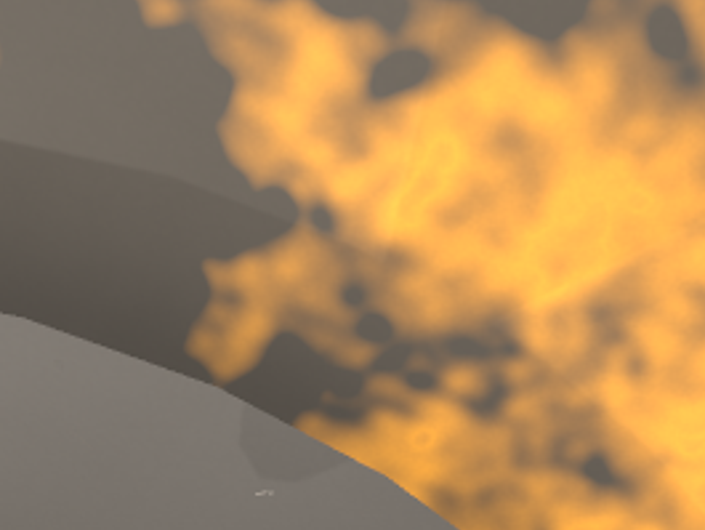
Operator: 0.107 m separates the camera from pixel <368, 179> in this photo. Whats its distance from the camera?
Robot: 0.107 m
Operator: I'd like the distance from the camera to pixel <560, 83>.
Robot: about 0.101 m
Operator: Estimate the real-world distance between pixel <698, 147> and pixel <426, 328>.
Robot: about 0.03 m
